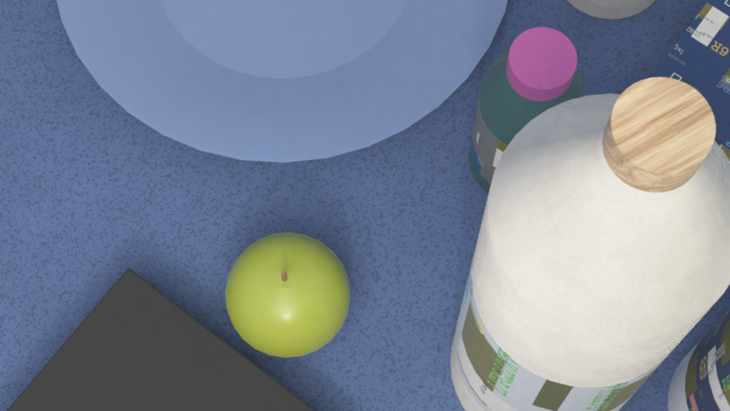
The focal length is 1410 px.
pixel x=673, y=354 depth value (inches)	27.5
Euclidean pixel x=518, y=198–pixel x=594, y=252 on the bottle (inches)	1.4
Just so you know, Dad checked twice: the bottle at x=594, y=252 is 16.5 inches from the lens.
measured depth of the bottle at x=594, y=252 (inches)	16.5
